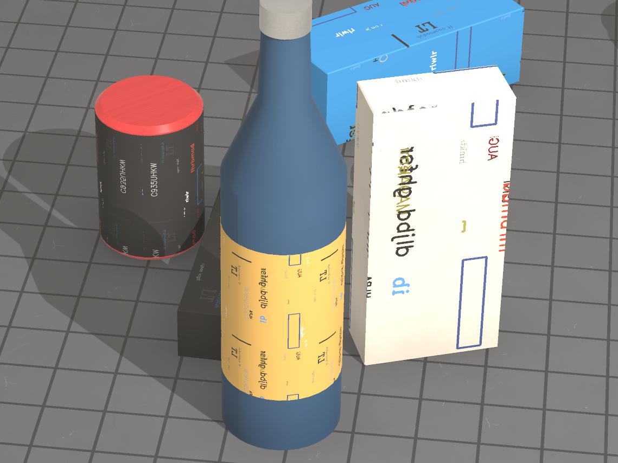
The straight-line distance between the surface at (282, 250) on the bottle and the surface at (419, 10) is 0.46 metres.
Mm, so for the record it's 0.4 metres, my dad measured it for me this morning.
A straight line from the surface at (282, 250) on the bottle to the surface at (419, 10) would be 0.4 metres long.
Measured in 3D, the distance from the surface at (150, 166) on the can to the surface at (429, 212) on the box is 0.19 metres.
